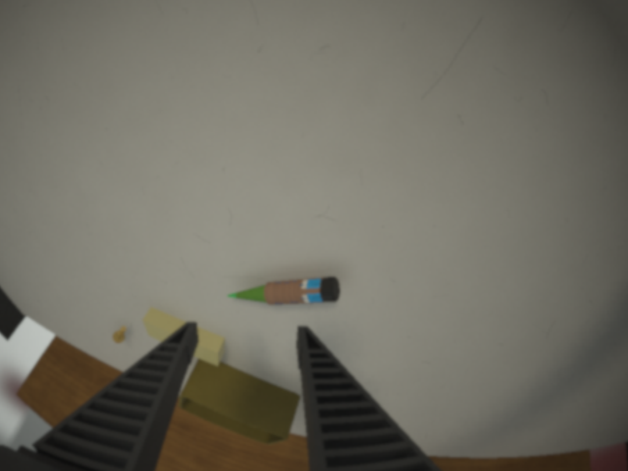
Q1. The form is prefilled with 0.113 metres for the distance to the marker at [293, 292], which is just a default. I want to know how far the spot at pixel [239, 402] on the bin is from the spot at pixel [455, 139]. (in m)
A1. Going straight from the spot at pixel [239, 402] on the bin to the spot at pixel [455, 139] covers 0.327 metres.

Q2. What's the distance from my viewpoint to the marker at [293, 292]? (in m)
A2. Along the camera's viewing axis, the marker at [293, 292] is 0.189 metres out.

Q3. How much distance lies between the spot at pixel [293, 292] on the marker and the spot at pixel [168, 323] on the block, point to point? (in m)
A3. Taking depth into account, the spot at pixel [293, 292] on the marker and the spot at pixel [168, 323] on the block are 0.168 metres apart.

